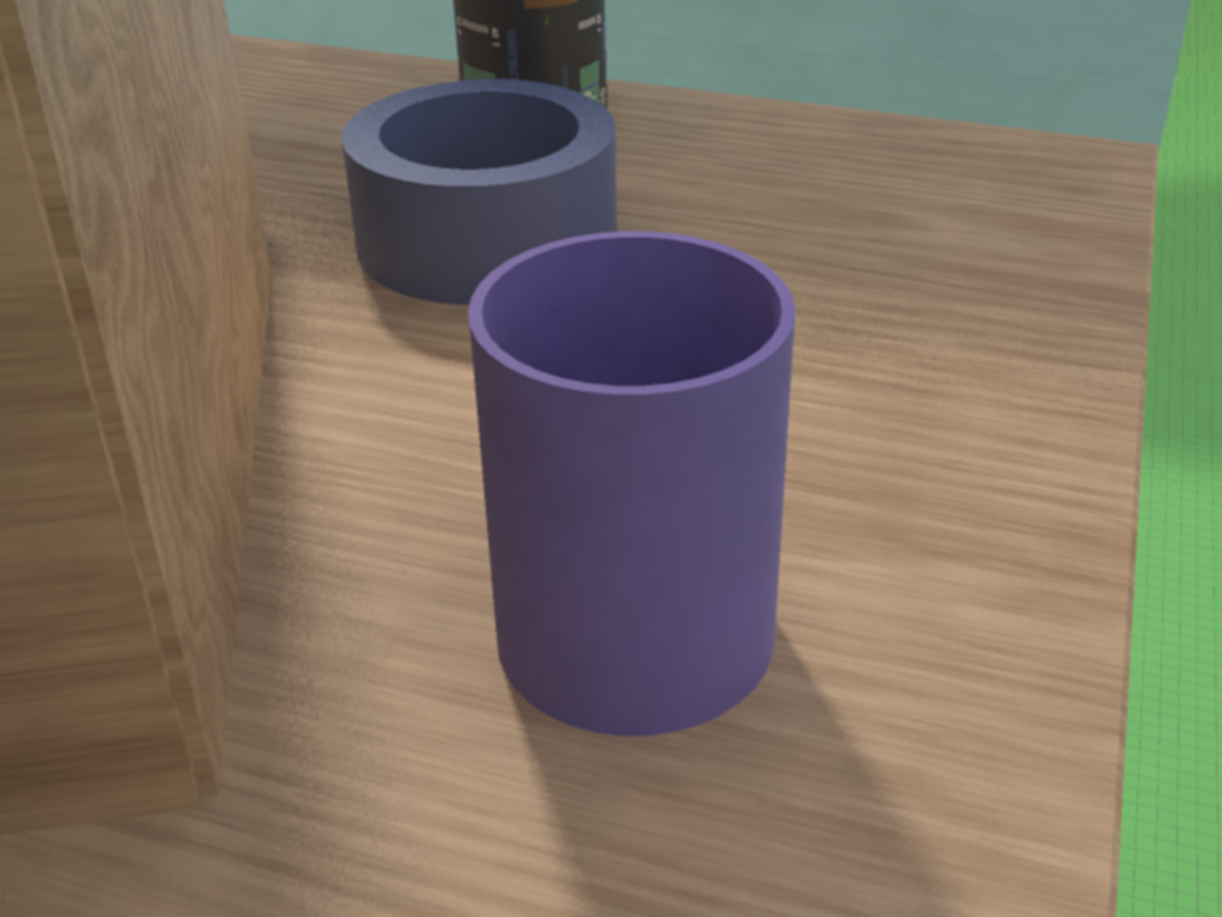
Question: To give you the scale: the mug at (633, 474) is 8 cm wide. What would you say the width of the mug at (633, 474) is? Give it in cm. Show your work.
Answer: Real size = 8.0 cm (your figure)
There's nothing to calculate: the width is 8.0 cm.
